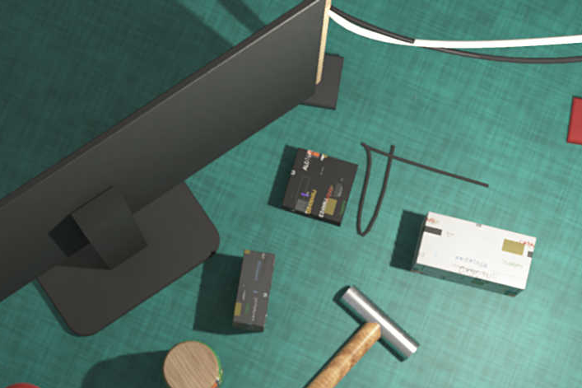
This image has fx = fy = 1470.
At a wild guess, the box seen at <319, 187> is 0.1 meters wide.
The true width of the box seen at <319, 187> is 0.08 meters.
